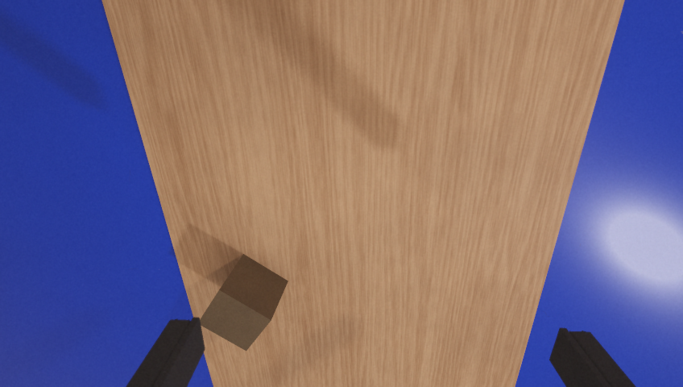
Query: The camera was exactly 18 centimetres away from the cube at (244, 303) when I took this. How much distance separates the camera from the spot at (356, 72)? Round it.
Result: 15 centimetres
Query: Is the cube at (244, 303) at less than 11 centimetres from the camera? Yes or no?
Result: No
